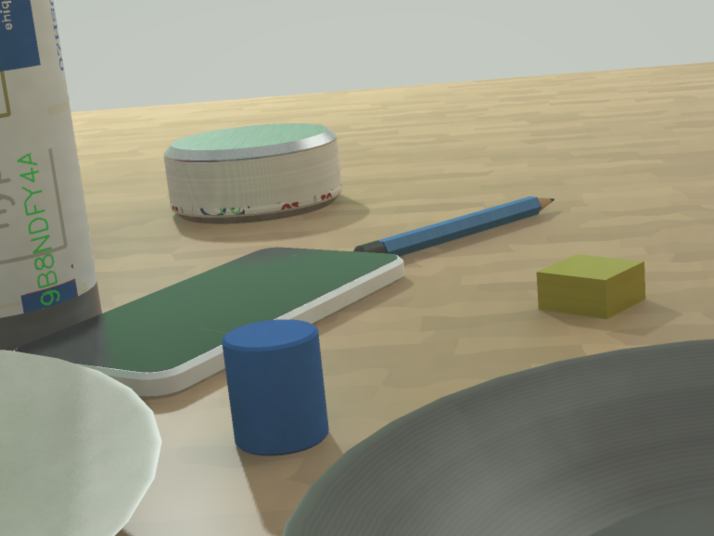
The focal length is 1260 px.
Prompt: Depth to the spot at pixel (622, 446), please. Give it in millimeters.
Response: 270 millimetres

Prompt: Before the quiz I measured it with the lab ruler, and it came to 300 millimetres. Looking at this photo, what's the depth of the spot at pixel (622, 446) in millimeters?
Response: 300 millimetres

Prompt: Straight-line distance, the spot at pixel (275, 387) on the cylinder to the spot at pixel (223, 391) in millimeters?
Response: 66 millimetres

